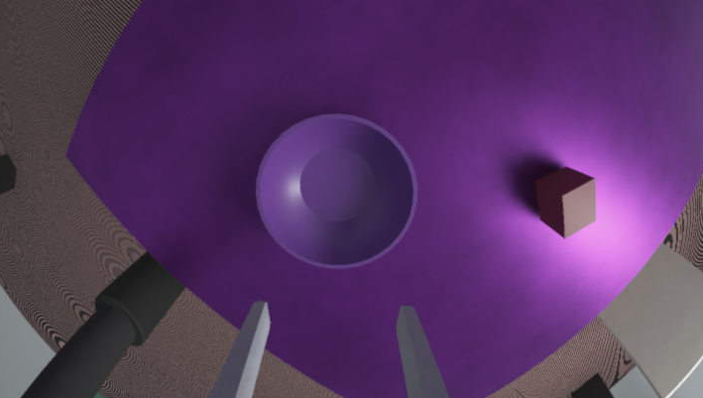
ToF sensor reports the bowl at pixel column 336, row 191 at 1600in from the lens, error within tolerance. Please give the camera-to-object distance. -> That 1600in doesn't fit this picture. I'd estimate 8.6in.
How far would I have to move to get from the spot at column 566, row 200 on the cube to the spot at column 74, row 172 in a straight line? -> 82in.
